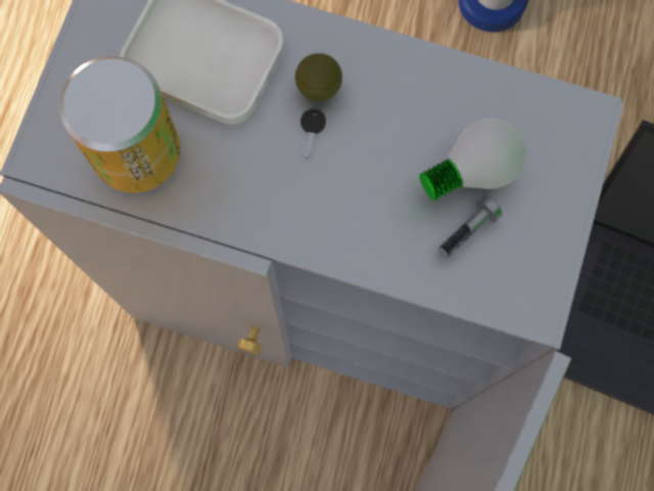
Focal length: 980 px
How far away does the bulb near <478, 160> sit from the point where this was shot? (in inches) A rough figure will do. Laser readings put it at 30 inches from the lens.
30 inches
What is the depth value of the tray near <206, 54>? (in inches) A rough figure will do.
33 inches
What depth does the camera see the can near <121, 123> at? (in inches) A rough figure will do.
28 inches
